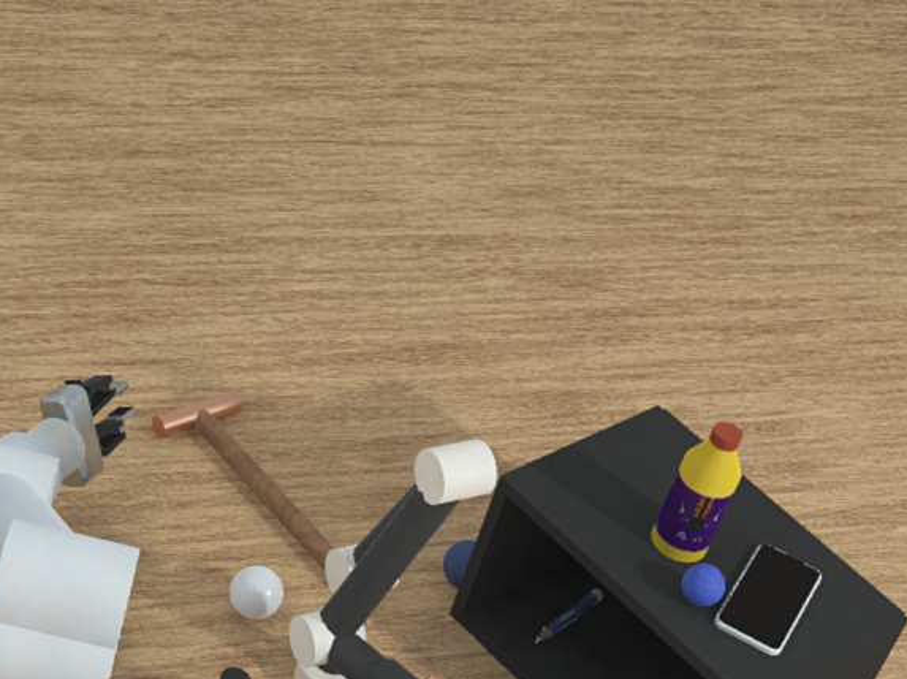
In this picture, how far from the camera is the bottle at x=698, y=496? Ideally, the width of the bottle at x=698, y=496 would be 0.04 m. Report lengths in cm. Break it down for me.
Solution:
True size ≈ 5.8 cm
Edges: (674, 479), (727, 502)
Size in the image = √((727 − 674)² + (502 − 479)²) = 58 px
Focal length ≈ 2280 px
Depth = focal length × true size / size in the image = 2280 × 5.8 / 58 = 228.0 cm
